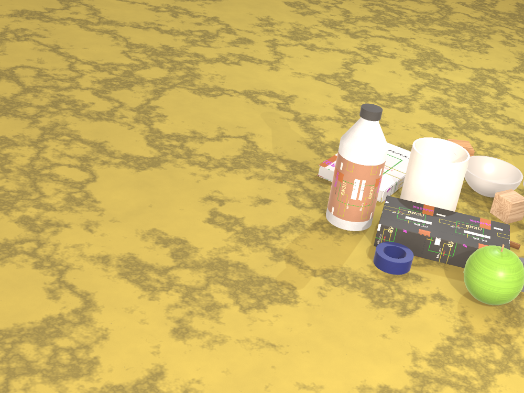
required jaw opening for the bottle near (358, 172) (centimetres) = 7
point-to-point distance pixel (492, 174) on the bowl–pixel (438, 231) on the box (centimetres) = 30
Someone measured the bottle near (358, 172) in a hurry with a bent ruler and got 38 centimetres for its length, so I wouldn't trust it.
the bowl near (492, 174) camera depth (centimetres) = 146
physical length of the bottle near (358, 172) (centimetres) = 18
